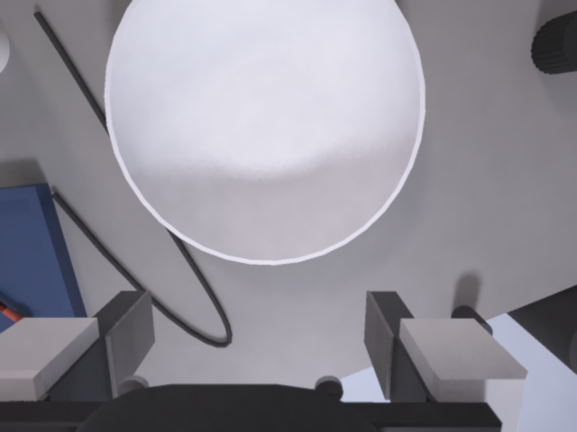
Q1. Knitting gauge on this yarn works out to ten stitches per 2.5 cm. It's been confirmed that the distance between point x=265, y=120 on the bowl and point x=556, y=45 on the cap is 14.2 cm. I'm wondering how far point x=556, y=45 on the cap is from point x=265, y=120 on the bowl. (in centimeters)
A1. 14.2 cm

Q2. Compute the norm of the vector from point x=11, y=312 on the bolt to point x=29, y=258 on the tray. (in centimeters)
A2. 3.5 cm

